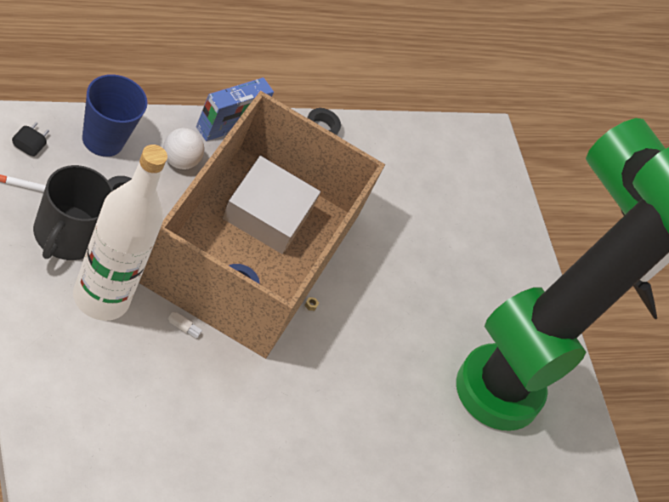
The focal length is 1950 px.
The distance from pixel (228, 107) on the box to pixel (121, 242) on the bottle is 0.39 m.
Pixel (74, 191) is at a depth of 2.58 m.
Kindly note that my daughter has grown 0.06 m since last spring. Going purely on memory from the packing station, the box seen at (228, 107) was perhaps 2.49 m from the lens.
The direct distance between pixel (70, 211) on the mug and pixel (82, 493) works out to 0.42 m.
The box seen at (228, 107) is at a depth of 2.71 m.
